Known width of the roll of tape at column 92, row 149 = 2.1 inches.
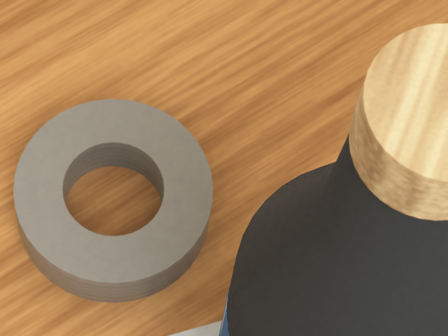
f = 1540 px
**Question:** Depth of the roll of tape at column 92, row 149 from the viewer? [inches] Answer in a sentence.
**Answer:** In camera coordinates, the roll of tape at column 92, row 149 has a depth of 16.7 inches.

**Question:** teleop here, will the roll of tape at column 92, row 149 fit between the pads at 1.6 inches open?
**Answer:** No

